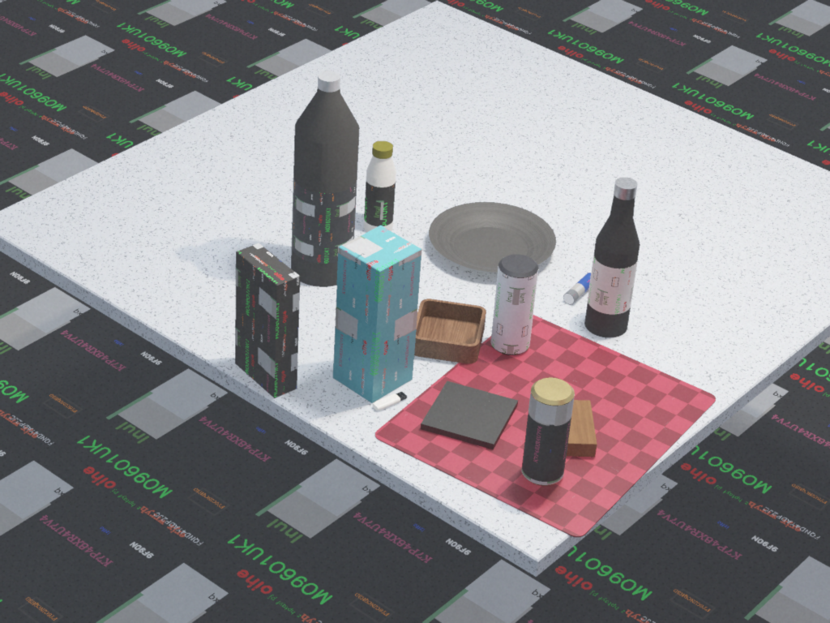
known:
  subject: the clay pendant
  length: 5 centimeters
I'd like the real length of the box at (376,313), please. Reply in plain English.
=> I make the box at (376,313) about 23 centimeters.
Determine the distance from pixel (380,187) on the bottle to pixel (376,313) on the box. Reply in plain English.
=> Looks like 40 centimeters.
